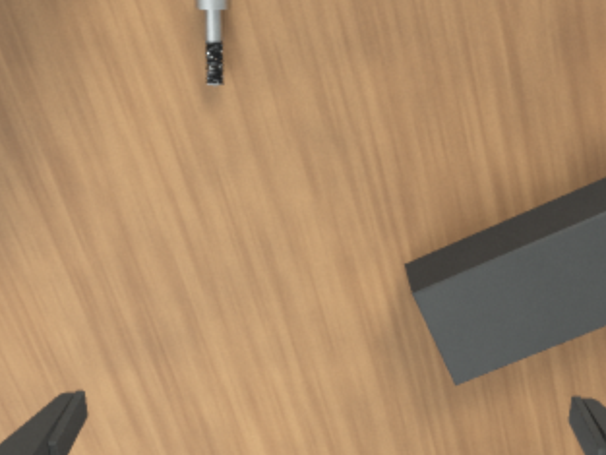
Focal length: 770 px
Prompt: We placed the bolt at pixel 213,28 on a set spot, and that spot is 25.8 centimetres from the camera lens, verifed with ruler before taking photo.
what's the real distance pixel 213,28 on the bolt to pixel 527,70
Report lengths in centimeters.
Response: 10.9

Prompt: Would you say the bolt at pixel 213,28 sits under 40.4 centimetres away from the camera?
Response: yes

